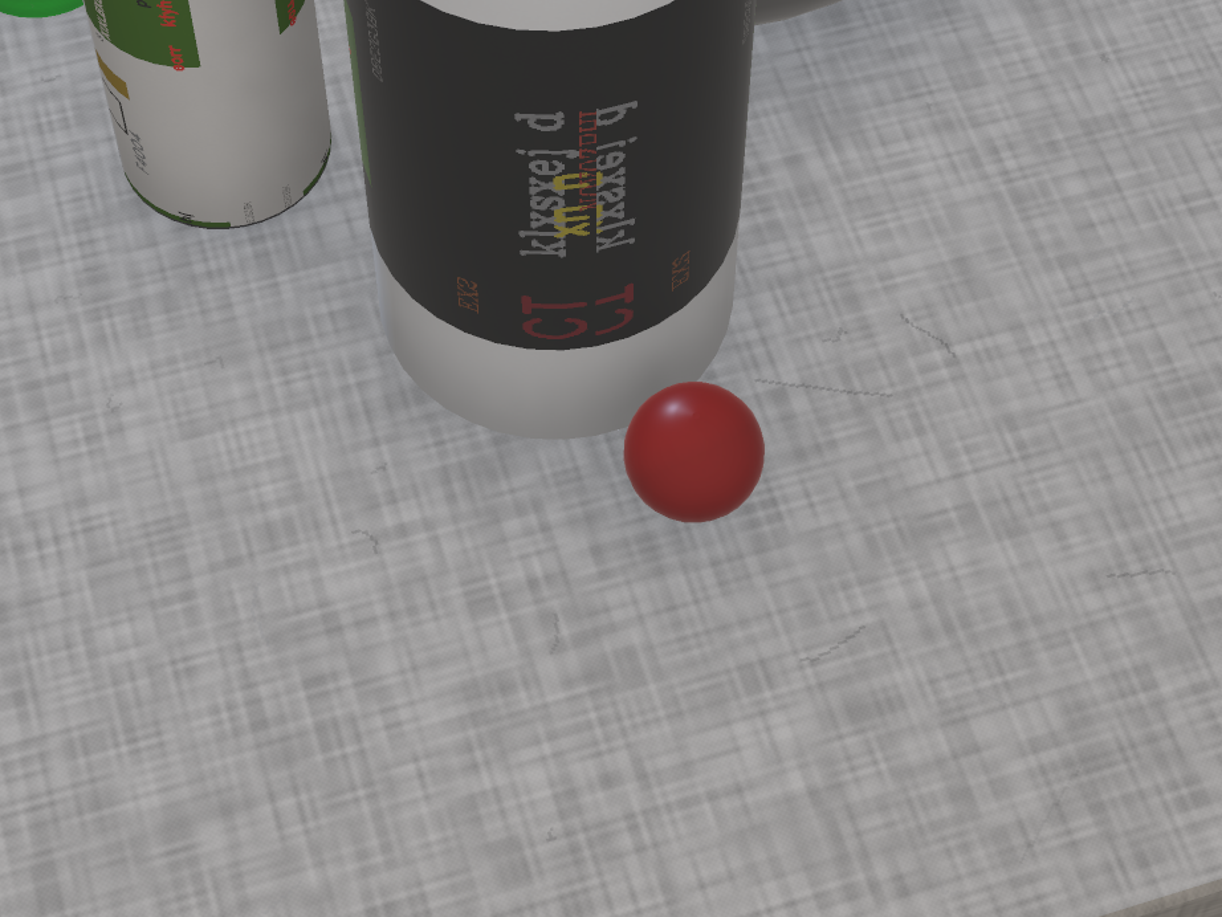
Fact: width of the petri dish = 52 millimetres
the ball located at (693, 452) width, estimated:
32 millimetres
